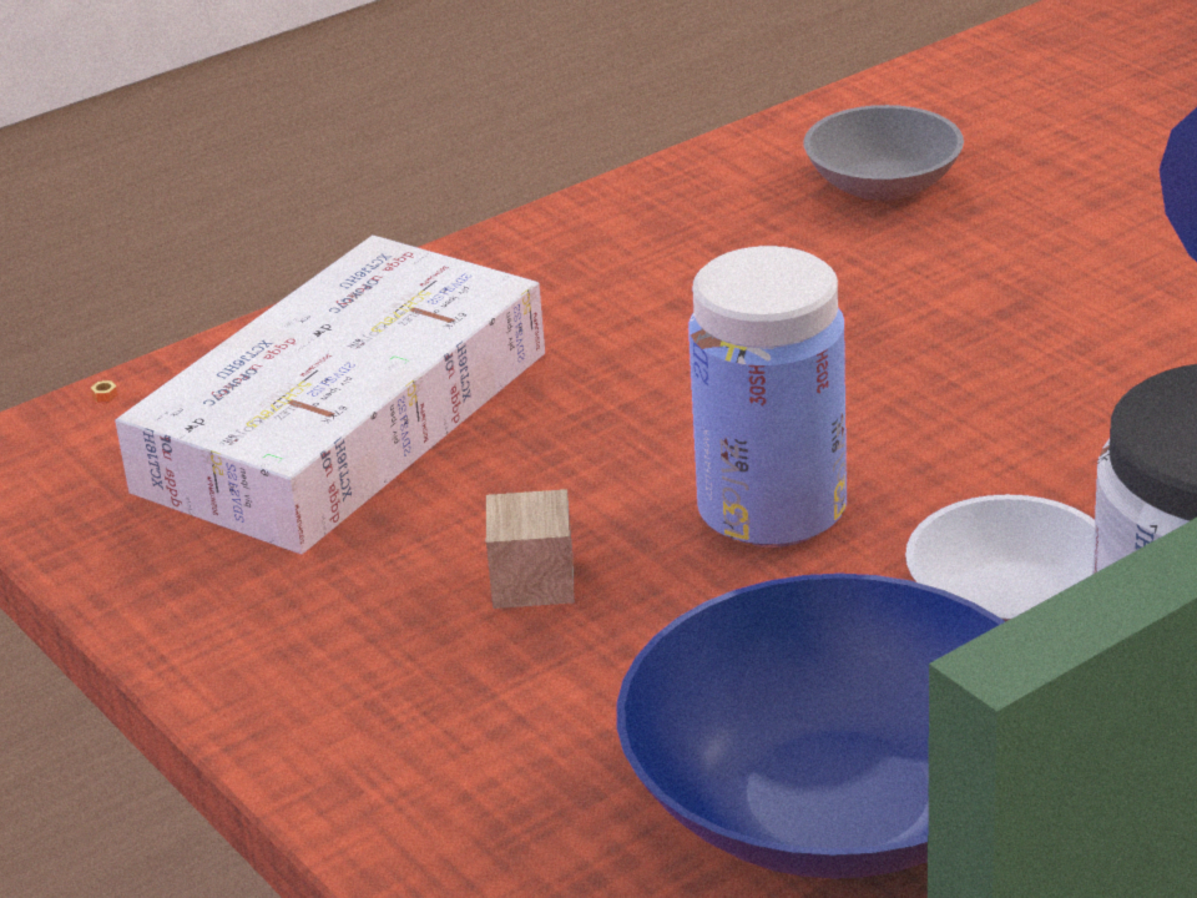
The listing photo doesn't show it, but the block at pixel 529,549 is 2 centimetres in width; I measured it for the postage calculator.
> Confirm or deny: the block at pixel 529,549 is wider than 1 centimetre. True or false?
True.
